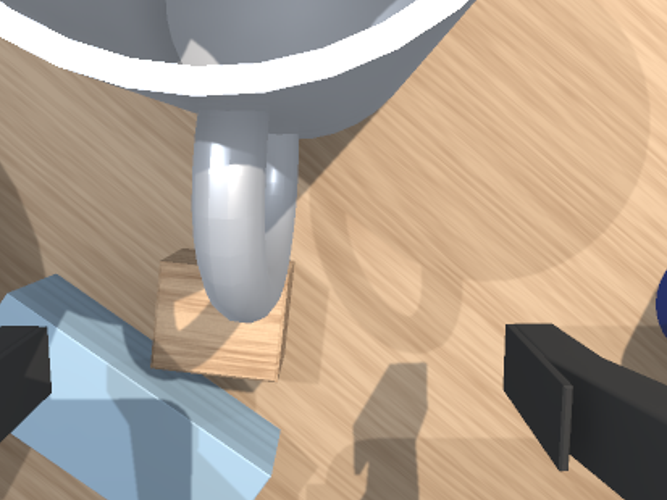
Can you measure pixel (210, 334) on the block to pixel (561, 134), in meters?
Around 0.119 meters, point to point.
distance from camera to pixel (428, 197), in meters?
I'd estimate 0.168 meters.
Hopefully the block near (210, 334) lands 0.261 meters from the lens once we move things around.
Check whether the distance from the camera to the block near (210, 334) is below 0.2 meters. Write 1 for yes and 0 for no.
1
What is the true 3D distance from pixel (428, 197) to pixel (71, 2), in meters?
They're about 0.112 meters apart.
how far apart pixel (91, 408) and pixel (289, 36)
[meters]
They're about 0.118 meters apart.
